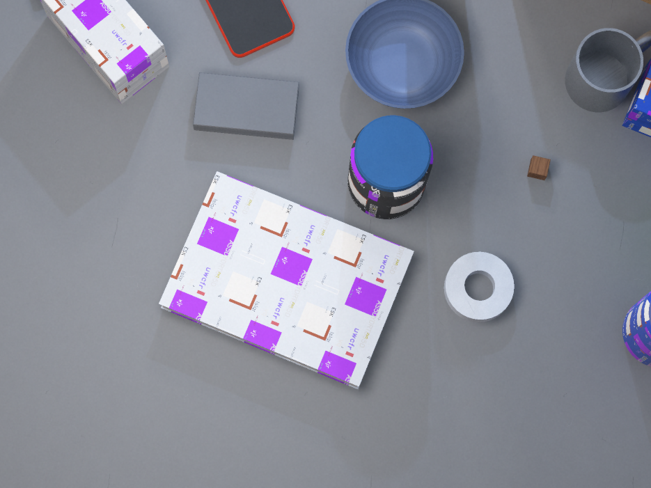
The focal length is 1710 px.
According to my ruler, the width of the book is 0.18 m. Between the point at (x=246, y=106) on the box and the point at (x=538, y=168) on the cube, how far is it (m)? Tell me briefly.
Straight line: 0.37 m.
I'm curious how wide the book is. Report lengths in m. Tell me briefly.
0.18 m
